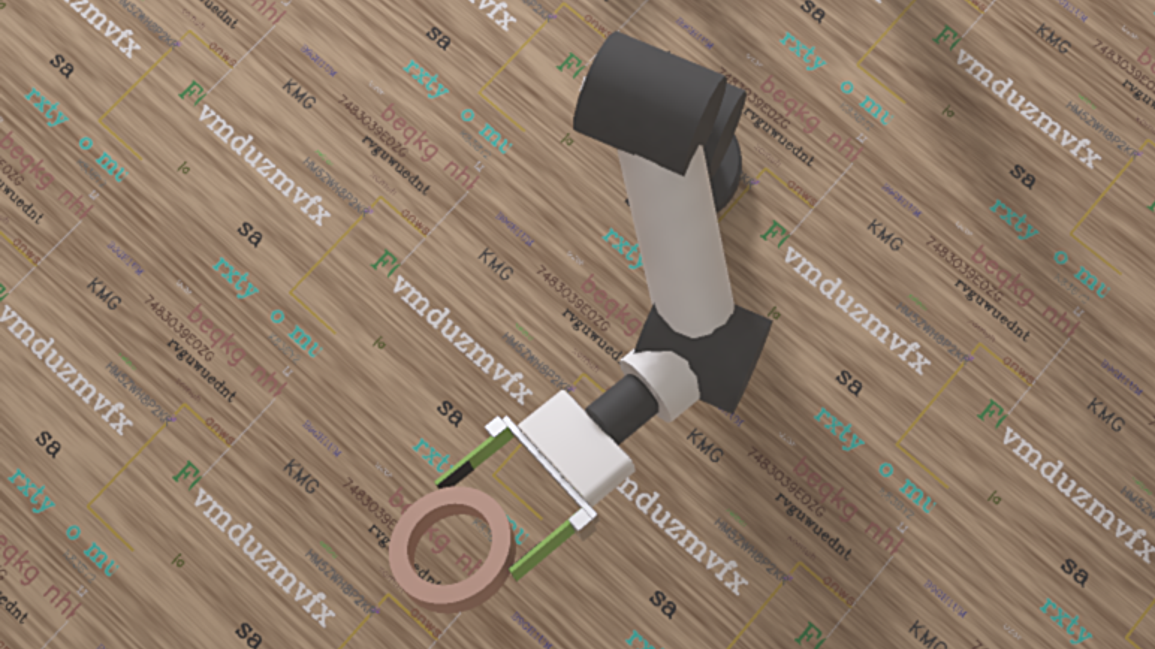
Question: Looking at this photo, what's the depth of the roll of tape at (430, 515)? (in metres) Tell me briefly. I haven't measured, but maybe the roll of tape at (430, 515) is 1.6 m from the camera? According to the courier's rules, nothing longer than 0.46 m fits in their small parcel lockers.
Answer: Depth: 1.4 m.

